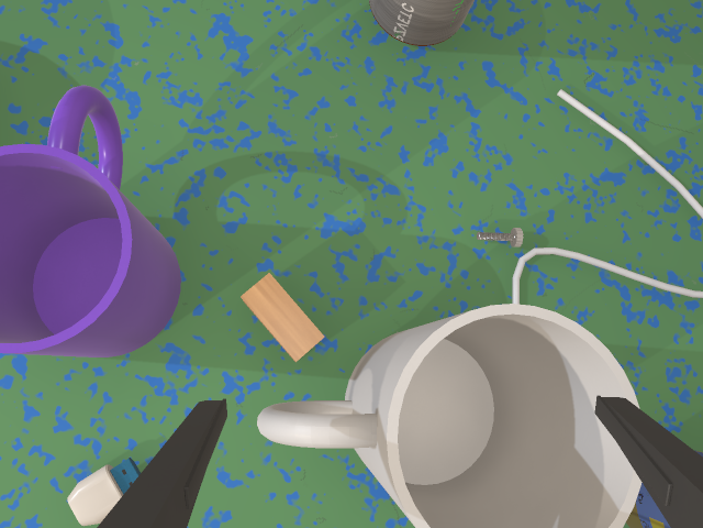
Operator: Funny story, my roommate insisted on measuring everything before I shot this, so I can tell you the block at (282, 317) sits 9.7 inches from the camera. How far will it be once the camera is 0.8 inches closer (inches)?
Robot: 8.9
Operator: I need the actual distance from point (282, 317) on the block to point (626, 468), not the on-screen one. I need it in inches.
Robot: 5.6
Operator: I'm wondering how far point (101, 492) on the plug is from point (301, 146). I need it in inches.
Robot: 7
